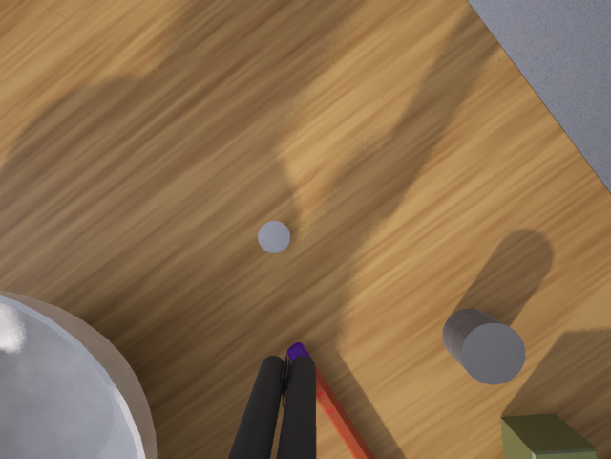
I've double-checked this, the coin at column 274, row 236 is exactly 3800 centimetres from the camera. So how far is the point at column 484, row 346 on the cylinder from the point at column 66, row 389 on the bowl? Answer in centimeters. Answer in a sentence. I'd say 23.6 centimetres.
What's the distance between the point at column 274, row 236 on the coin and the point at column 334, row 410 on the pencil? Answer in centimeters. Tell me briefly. roughly 10.2 centimetres
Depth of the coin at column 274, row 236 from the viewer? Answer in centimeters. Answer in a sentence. It looks closer to 19 centimetres, so I'd double-check that 3800 centimetres.
